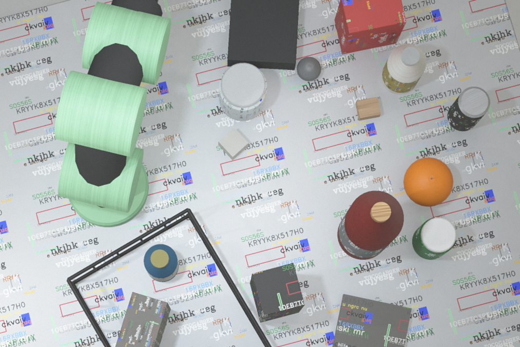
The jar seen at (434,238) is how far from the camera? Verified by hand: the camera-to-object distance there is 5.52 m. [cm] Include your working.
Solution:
Depth ≈ 552.0 cm, as given
Answer: 552.0 cm
